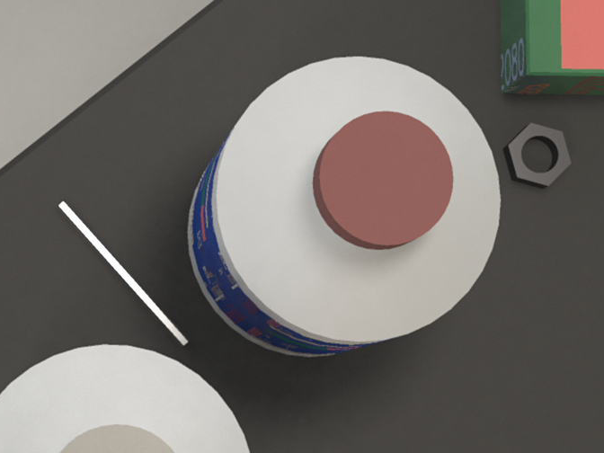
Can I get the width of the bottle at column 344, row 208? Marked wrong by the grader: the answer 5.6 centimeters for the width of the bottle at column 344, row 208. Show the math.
Distance ~ 56.6 cm
Endpoints: (303, 67), (378, 341)
Span in pixels = sqrt((378 - 303)**2 + (341 - 67)**2) = 284 px
Focal length ~ 2370 px
Actual span = distance * span in pixels / focal length = 56.6 * 284 / 2370 = 6.8 cm
